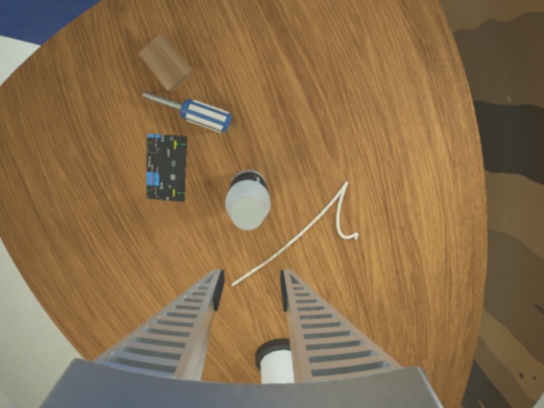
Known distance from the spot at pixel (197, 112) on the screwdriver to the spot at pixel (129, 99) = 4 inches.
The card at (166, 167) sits 13 inches from the camera.
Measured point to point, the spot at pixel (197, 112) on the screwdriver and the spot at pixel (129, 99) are 4 inches apart.
